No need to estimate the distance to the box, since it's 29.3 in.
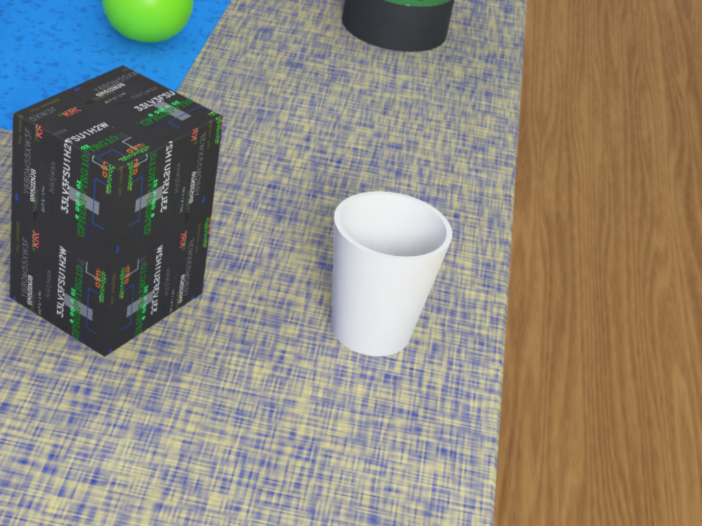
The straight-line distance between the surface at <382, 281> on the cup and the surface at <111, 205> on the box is 6.5 in.
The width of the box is 4.6 in.
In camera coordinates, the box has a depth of 29.3 in.
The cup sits 31.6 in from the camera.
